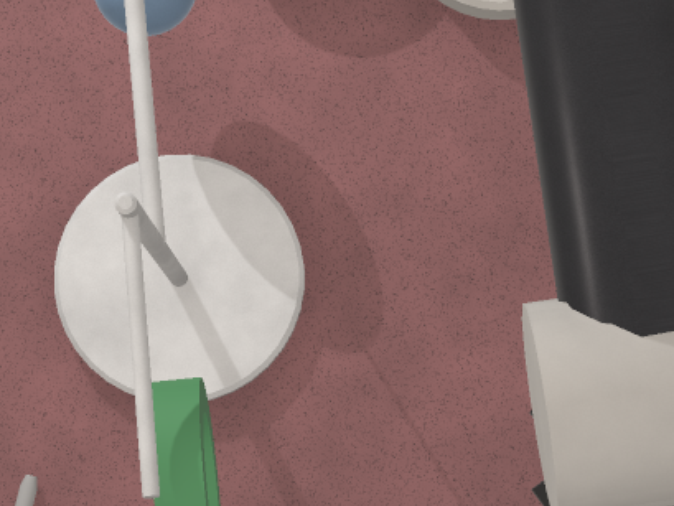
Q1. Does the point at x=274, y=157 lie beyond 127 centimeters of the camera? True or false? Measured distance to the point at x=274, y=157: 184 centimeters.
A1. true

